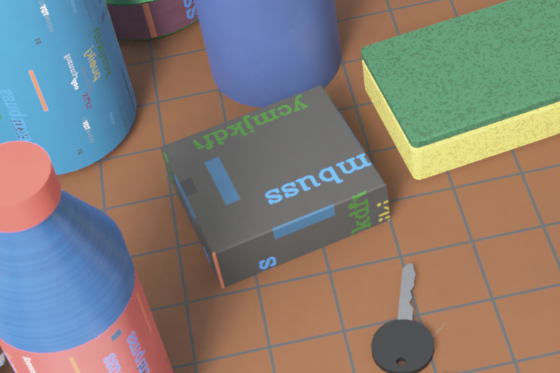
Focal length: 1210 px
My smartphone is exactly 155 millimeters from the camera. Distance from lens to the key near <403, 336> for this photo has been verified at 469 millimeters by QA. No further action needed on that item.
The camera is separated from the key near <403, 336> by 469 millimeters.
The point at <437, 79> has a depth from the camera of 525 millimeters.
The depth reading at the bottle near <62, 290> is 371 millimeters.
